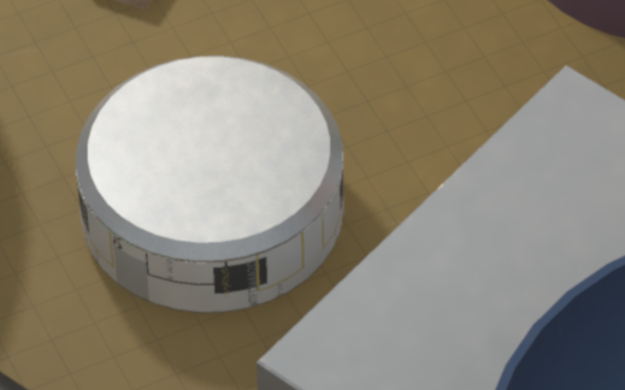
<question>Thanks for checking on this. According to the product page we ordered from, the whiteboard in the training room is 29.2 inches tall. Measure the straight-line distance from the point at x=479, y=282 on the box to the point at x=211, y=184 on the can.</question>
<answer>3.5 inches</answer>
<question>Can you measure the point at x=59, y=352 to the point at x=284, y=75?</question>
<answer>4.6 inches</answer>
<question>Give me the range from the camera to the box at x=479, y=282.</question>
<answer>40.5 inches</answer>
